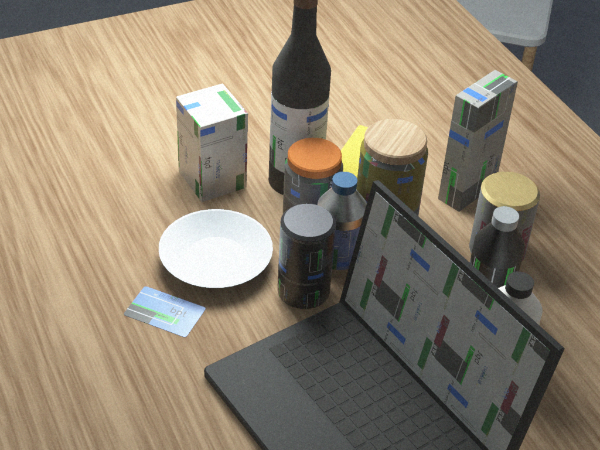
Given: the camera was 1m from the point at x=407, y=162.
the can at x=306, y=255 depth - 1m.
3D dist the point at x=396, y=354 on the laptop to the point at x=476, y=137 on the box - 0.2m.
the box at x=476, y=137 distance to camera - 1m.
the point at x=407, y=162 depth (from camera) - 1m.
